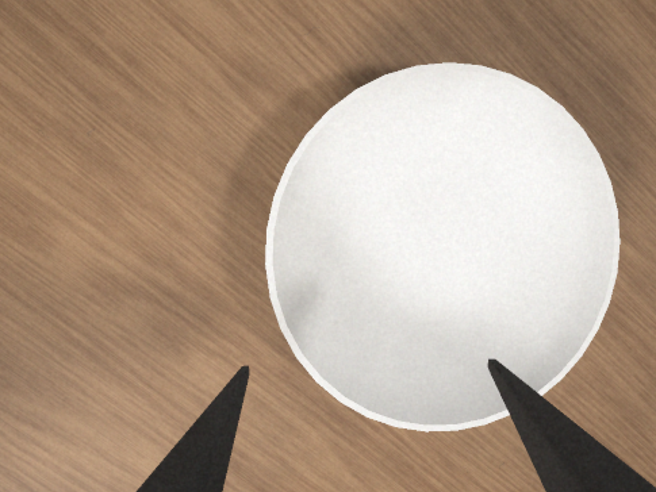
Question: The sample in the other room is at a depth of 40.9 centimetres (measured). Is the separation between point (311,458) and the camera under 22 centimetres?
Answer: No

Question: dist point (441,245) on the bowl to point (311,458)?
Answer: About 13.5 centimetres

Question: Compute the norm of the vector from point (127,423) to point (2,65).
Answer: About 18.2 centimetres

